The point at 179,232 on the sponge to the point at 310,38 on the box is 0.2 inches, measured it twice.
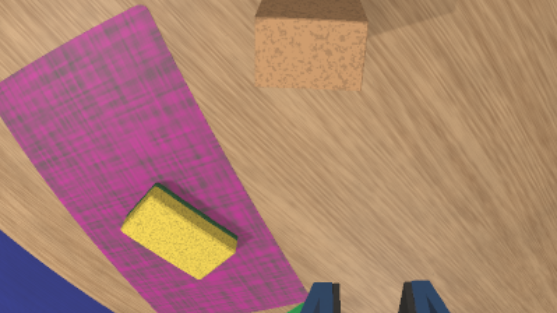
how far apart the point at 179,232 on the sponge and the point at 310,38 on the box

Roughly 10.4 inches. The 0.2 inches figure must have the wrong number or unit.

